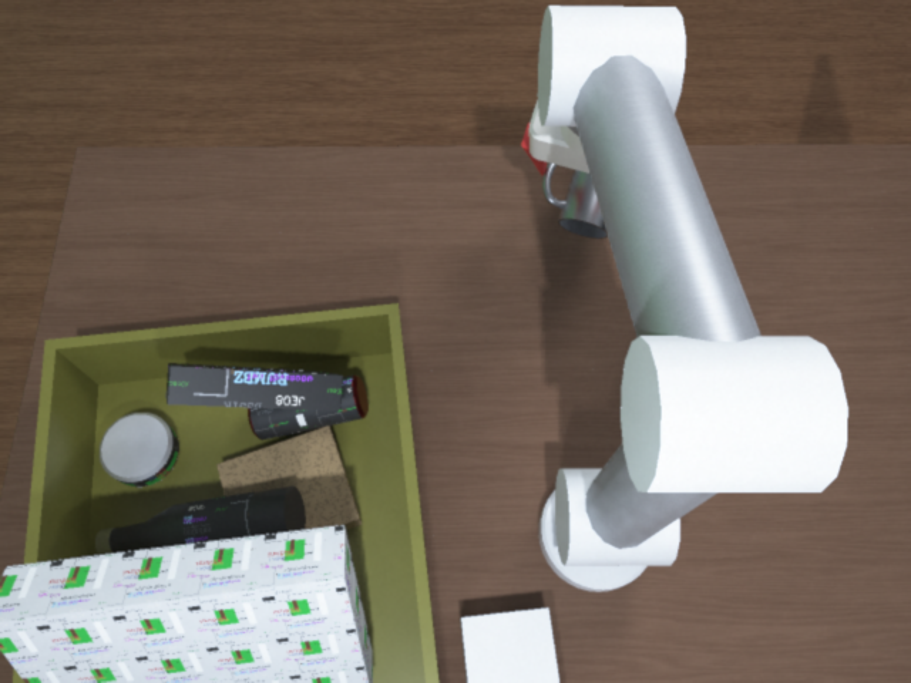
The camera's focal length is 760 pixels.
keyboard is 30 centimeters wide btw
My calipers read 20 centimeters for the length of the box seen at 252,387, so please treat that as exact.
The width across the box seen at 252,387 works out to 4.7 centimeters.
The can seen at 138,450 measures 10.6 centimeters across.
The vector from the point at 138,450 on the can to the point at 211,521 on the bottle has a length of 18.1 centimeters.
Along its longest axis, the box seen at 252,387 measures 20 centimeters.
